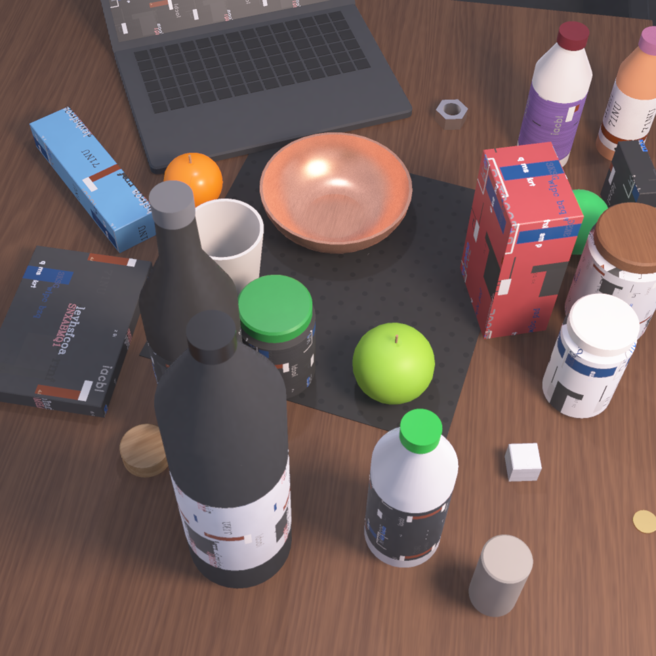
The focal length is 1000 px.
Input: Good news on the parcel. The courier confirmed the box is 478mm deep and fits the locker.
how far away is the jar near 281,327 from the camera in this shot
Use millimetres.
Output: approx. 848 mm
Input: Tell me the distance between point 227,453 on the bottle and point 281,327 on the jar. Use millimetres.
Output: approx. 226 mm
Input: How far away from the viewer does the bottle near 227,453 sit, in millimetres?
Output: approx. 638 mm
